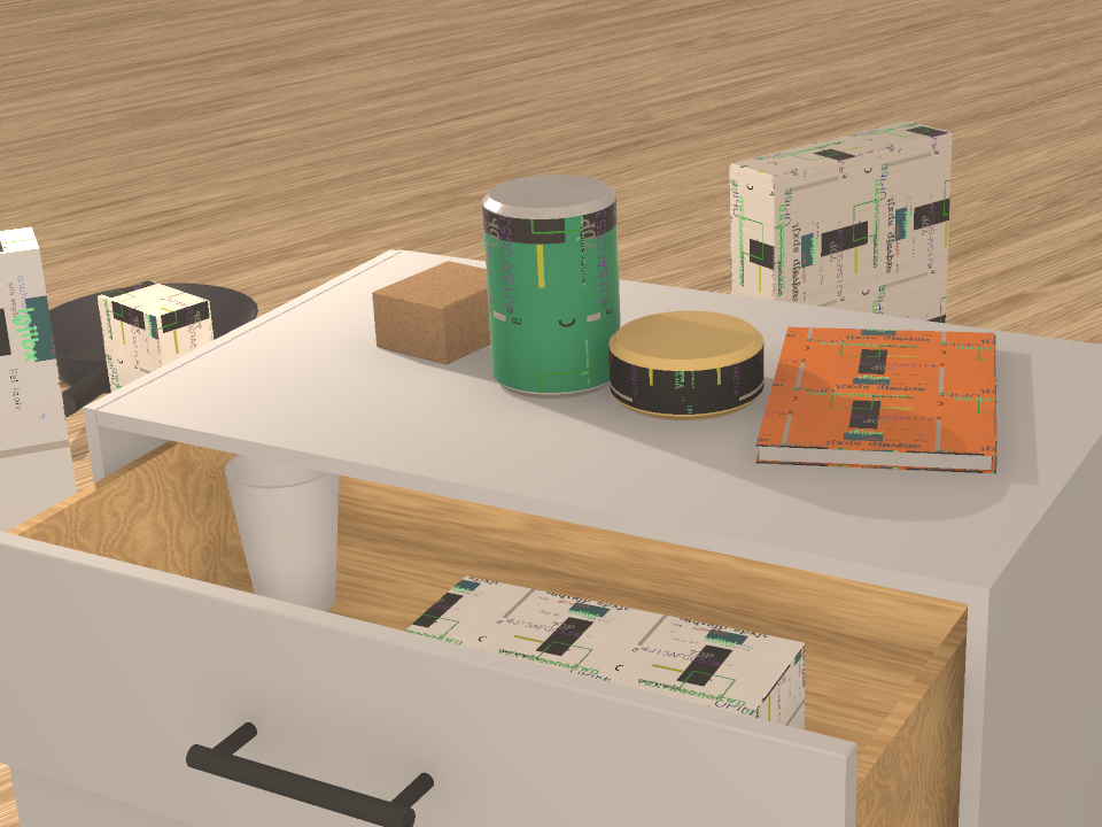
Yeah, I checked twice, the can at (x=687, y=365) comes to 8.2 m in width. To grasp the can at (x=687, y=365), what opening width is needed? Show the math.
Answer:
8.2 m can't be right, so I'll go by the picture.
Depth ≈ 103.7 cm
Edge pixels: (610, 365), (762, 365)
Apparent size = 762 - 610 = 152 px
Focal length ≈ 1910 px
True size = depth × apparent size / focal length = 103.7 × 152 / 1910 = 8.3 cm
